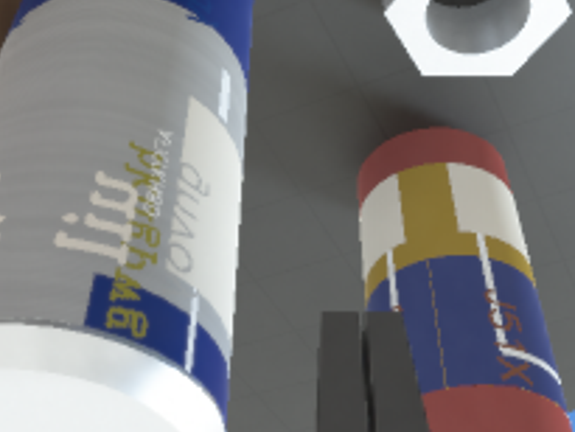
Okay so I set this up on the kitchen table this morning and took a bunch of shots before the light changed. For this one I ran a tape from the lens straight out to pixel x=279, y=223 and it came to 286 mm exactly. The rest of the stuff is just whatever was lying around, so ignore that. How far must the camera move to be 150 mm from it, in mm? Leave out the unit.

136

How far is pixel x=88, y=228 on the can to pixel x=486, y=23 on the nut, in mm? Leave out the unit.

132

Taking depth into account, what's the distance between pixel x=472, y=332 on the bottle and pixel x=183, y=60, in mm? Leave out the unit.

98

